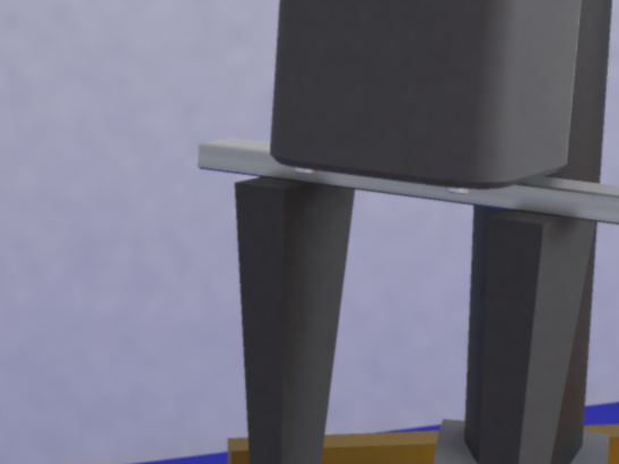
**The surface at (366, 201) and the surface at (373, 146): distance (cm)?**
Approx. 311.4 cm

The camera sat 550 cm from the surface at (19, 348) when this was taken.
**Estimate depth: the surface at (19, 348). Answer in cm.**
550 cm

